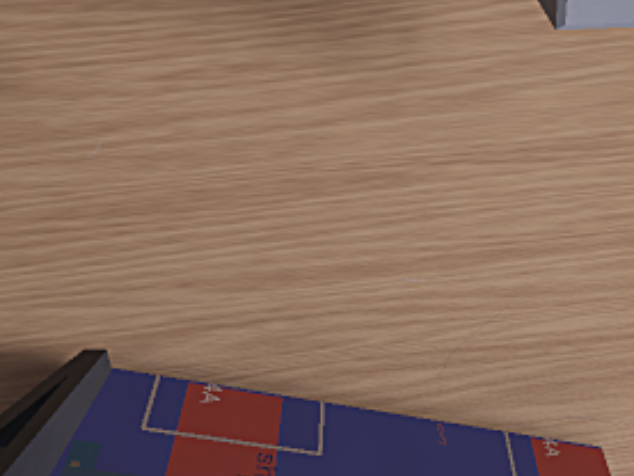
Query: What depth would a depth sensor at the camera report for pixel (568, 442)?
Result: I'd estimate 270 millimetres.
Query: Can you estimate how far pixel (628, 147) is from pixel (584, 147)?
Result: They're about 12 millimetres apart.
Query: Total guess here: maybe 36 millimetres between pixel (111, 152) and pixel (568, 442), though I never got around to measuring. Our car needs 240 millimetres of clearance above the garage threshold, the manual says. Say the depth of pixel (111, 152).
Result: About 213 millimetres.
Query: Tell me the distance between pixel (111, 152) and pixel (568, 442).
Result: Roughly 181 millimetres.
